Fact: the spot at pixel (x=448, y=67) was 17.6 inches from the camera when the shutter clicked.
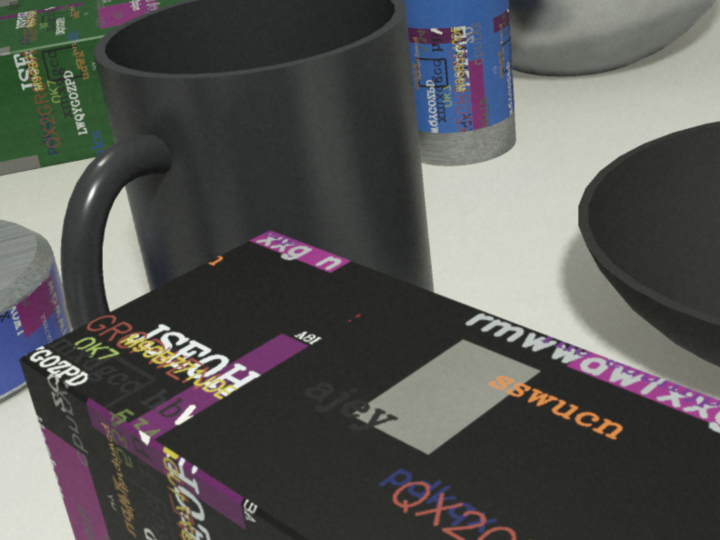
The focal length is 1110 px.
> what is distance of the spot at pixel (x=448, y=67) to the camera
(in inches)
17.6
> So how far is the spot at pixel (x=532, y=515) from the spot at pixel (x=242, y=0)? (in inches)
8.7
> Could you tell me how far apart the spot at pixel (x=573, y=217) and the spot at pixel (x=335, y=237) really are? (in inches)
6
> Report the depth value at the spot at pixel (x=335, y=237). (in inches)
11.3
